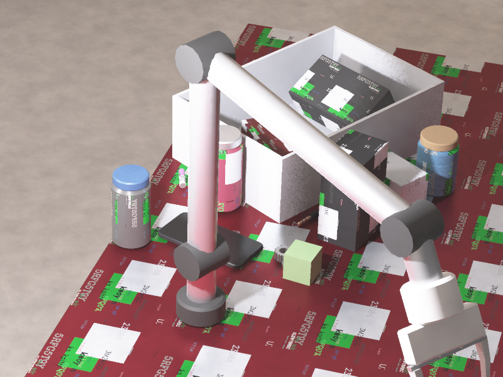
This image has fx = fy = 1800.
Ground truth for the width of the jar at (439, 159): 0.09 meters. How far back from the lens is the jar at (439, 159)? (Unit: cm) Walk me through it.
Physical span: about 9.0 cm (your figure)
Edges: (416, 159), (457, 163)
Span in the image = sqrt((457 - 416)^2 + (163 - 159)^2) = 41 px
Distance from the camera = focal length * physical span / span in the image = 1800 * 9.0 / 41 = 395.1 cm
